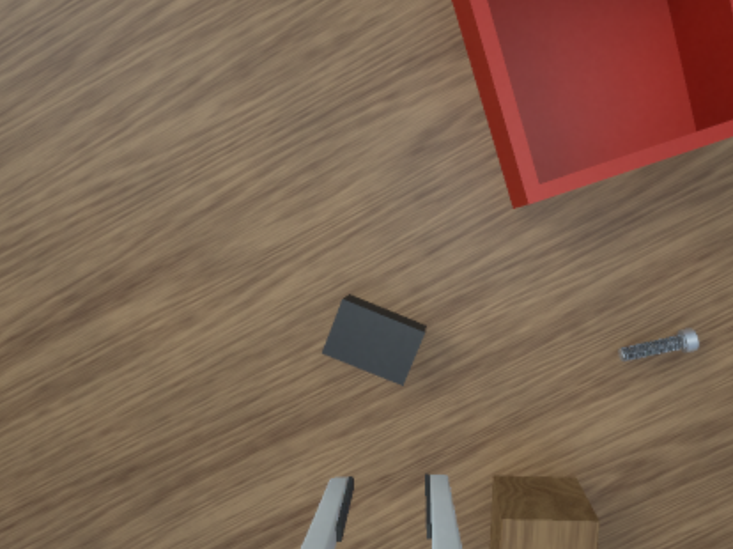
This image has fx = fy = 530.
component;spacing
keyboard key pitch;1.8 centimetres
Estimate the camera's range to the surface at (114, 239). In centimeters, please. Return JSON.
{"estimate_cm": 30.3}
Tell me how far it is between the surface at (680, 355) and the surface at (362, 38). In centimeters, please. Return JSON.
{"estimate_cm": 23.1}
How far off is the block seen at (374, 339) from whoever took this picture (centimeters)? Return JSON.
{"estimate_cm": 26.6}
